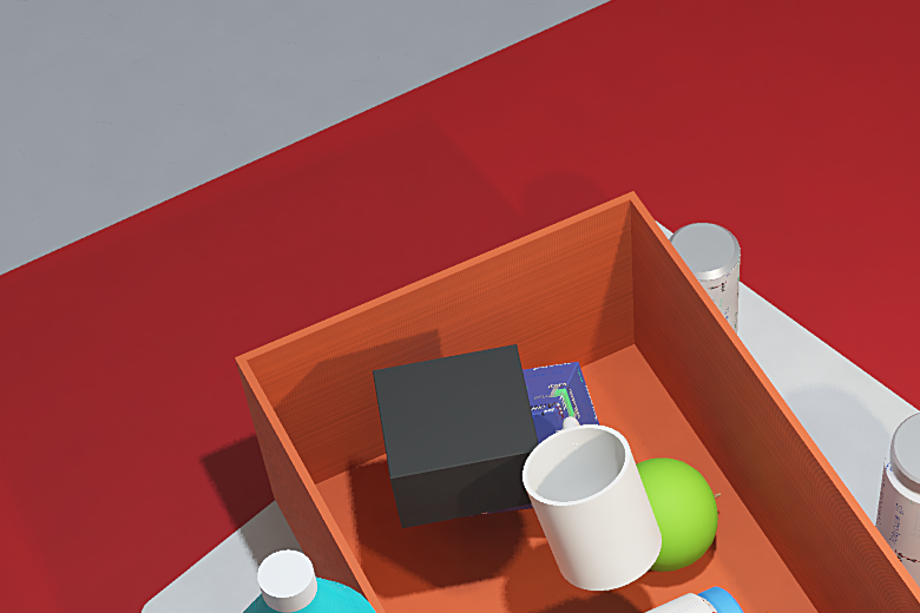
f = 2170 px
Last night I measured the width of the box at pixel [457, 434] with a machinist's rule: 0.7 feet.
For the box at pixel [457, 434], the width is 0.7 feet.
